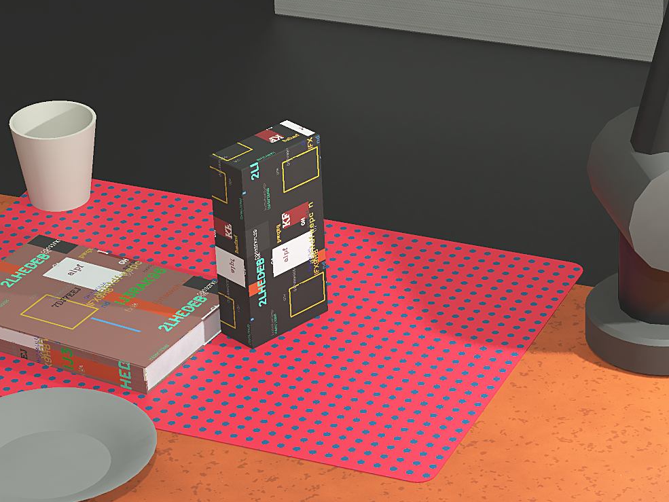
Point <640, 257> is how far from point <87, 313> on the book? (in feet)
About 1.5 ft, straight-line.
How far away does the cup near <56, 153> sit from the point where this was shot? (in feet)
Approximately 8.8 ft.
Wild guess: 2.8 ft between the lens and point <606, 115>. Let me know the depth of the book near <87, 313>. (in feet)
It's roughly 8.2 ft from the lens.
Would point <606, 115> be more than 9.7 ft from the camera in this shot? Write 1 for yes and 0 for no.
1
